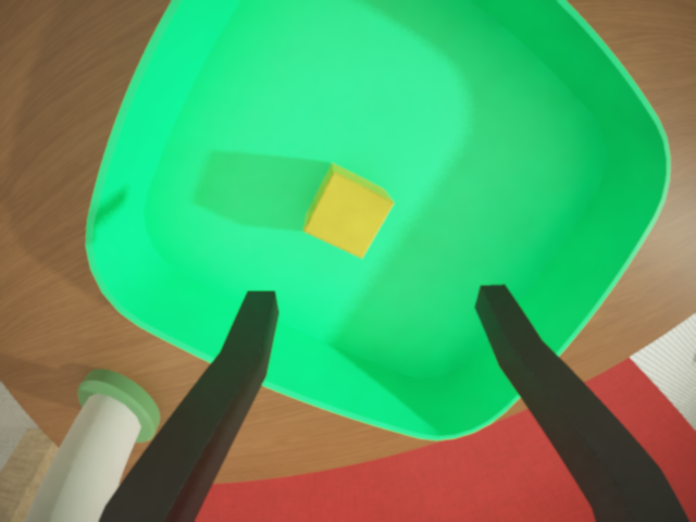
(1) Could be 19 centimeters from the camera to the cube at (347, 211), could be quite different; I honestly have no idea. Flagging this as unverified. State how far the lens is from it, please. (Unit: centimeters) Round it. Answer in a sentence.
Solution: The depth of the cube at (347, 211) is 17 centimeters.
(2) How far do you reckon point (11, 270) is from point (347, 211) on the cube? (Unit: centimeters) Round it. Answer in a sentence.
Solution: Point (347, 211) on the cube and point (11, 270) are 32 centimeters apart.
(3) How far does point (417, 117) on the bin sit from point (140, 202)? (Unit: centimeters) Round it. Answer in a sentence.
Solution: The straight-line distance between point (417, 117) on the bin and point (140, 202) is 18 centimeters.
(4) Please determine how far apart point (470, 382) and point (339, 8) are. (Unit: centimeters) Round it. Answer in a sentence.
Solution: Taking depth into account, point (470, 382) and point (339, 8) are 28 centimeters apart.
